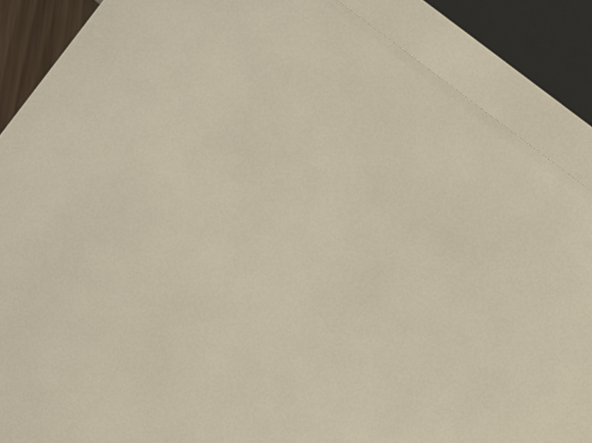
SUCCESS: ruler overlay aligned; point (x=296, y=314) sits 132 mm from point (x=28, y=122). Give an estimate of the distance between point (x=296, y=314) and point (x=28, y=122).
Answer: 132 mm
